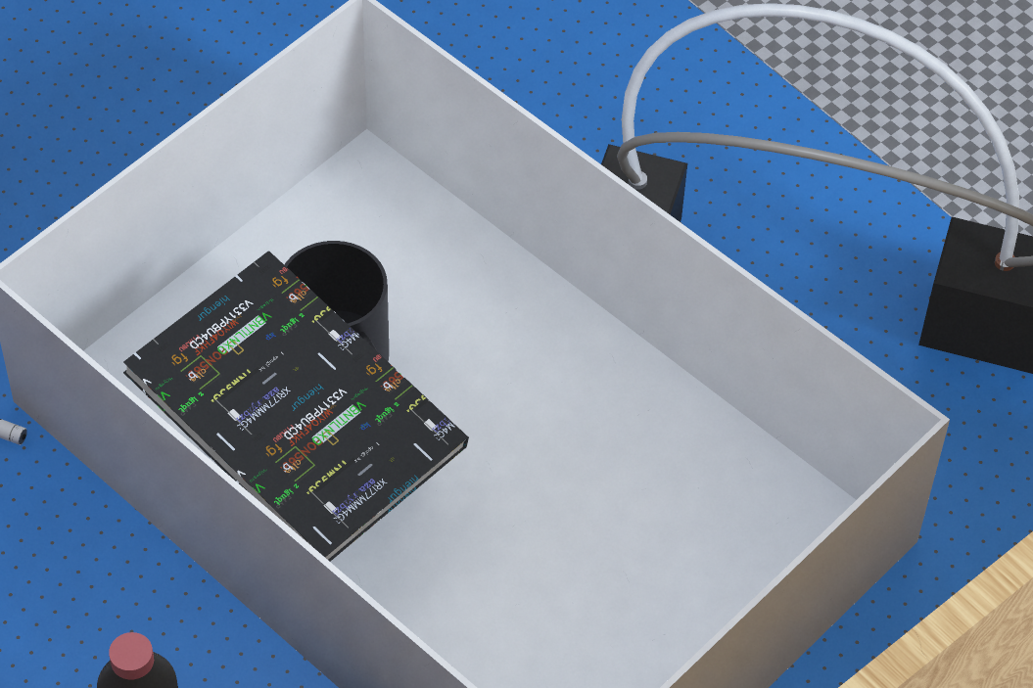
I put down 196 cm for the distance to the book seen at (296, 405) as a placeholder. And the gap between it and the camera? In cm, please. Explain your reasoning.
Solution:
Actual size: about 22.3 cm
Edges: (191, 309), (398, 503)
Size in the image = sqrt((398 - 191)^2 + (503 - 309)^2) = 284 px
Focal length: about 2800 px
Depth = focal length * actual size / size in the image = 2800 * 22.3 / 284 = 219.9 cm
